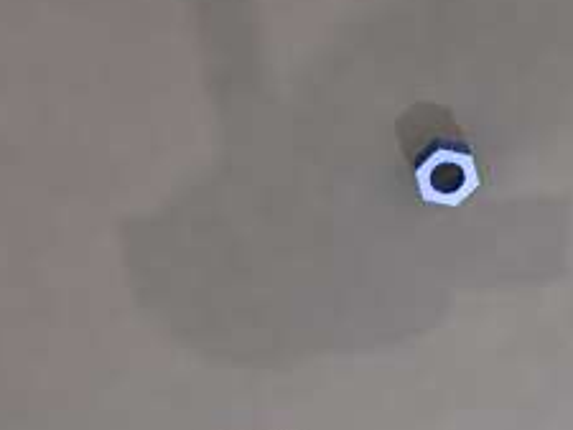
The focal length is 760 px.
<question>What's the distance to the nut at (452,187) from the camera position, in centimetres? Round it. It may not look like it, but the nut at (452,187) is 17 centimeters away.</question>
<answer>17</answer>
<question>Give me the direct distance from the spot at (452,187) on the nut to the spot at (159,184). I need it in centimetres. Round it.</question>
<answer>7</answer>
